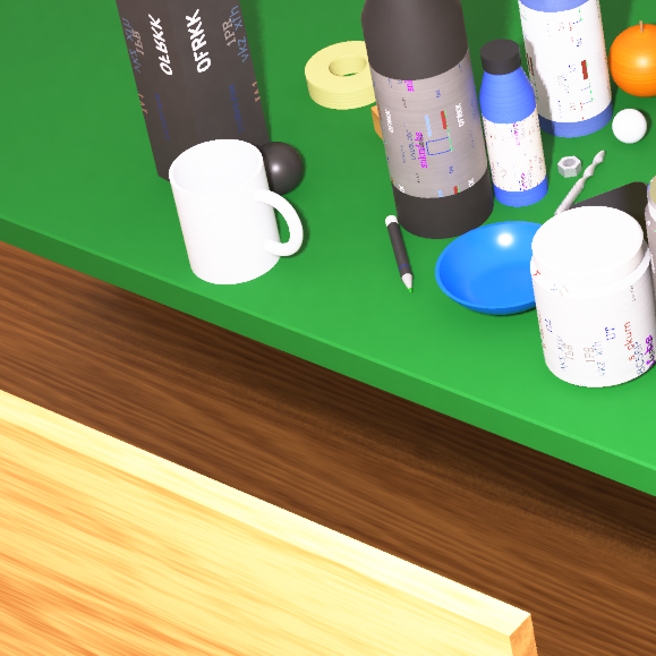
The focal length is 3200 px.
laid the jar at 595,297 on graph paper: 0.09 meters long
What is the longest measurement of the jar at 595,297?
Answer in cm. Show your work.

Actual size = 9.0 cm (from the question)
So the length is 9.0 cm.
